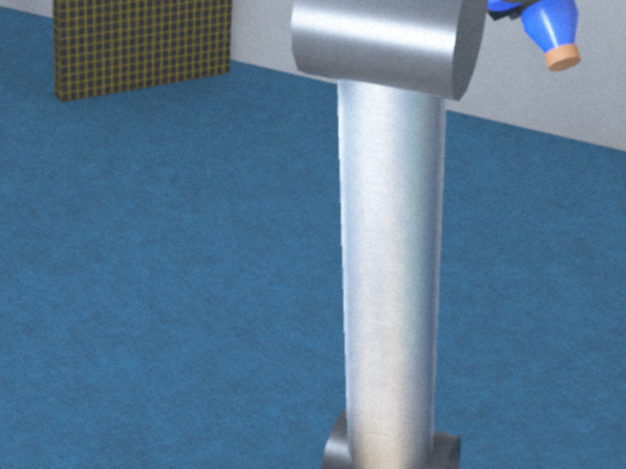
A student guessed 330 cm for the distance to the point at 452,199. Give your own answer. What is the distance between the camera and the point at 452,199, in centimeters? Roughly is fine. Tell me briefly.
It's roughly 324 cm from the lens.
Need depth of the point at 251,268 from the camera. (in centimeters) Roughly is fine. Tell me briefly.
I'd estimate 288 cm.
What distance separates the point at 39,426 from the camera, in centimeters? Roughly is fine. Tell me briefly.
Close to 233 cm.
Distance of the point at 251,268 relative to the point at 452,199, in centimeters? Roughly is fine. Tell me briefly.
Around 60 cm, point to point.
